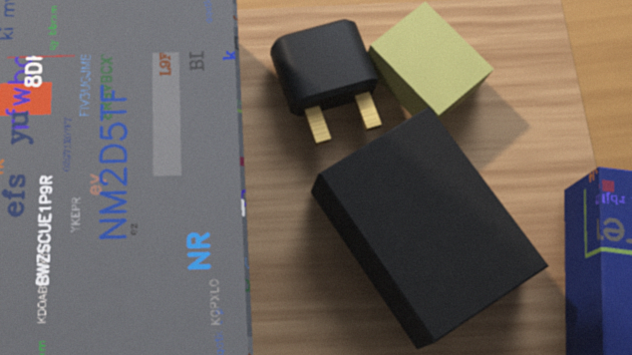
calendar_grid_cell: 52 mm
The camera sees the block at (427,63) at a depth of 349 mm.
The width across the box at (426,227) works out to 58 mm.
